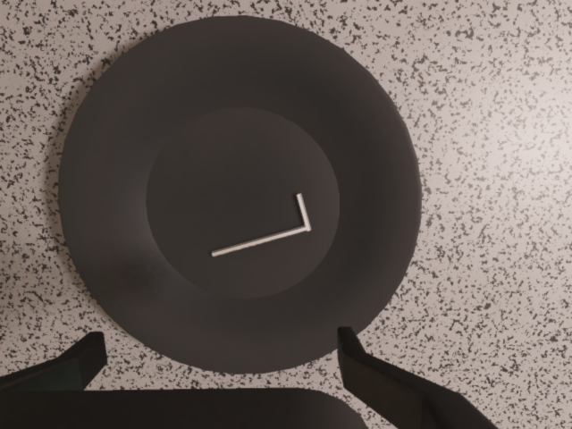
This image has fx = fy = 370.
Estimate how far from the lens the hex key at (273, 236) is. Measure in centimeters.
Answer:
Approx. 21.7 centimetres
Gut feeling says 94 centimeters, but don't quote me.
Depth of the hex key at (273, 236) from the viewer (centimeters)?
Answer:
Approx. 21.7 centimetres
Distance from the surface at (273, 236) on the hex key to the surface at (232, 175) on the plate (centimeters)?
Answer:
Approx. 4.3 centimetres
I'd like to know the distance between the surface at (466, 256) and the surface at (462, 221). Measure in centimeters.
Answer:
Approx. 2.3 centimetres
